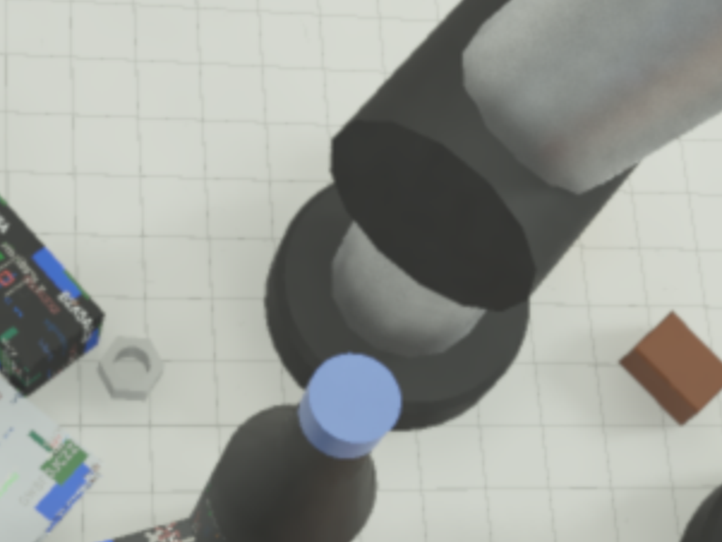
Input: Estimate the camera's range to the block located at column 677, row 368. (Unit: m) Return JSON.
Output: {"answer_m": 0.808}
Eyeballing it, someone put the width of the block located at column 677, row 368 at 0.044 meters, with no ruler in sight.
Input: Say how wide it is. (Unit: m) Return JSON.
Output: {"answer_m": 0.042}
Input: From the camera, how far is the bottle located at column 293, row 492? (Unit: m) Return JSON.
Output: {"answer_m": 0.587}
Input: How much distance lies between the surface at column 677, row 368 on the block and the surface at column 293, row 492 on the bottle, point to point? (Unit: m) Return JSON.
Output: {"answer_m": 0.288}
